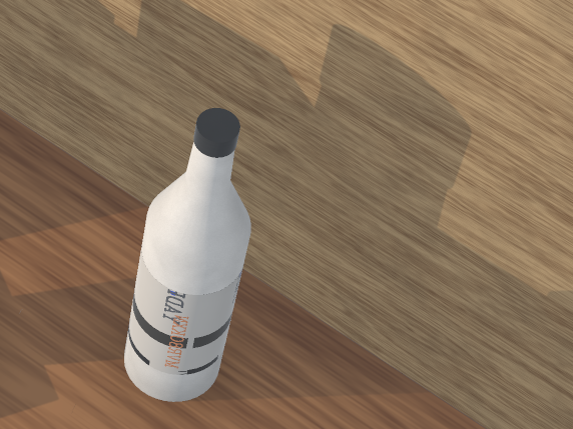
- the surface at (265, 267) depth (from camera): 2.21 meters
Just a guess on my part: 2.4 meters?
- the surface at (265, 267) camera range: 2.21 meters
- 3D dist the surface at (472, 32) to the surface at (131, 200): 0.31 meters
